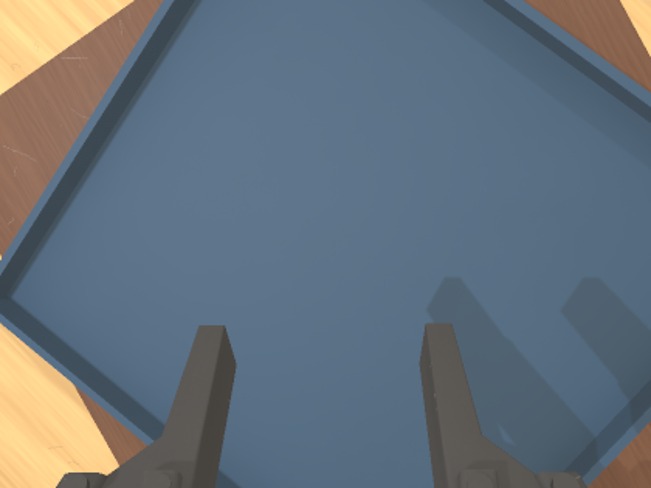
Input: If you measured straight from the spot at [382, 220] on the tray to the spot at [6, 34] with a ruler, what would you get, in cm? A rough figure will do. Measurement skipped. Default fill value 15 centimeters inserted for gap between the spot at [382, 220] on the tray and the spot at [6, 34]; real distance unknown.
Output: about 21 centimeters
